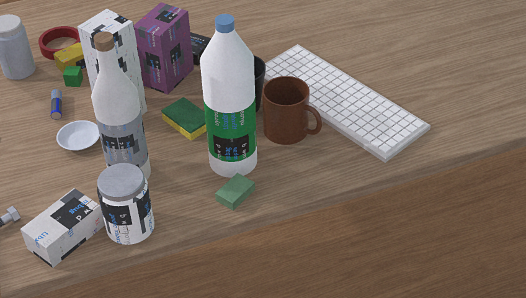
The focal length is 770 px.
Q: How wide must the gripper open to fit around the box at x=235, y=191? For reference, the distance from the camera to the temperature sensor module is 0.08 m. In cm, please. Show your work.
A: Depth ≈ 134.2 cm
Edge pixels: (227, 182), (243, 200)
Size in pixels = √((243 - 227)² + (200 - 182)²) = 24 px
True size = depth × size in pixels / focal length = 134.2 × 24 / 770 = 4.2 cm
